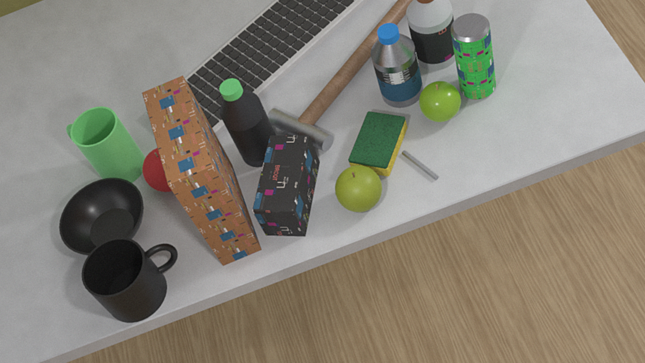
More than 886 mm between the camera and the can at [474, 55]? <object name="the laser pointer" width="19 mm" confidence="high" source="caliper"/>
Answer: Yes
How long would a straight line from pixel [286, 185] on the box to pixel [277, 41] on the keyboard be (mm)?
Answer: Roughly 329 mm
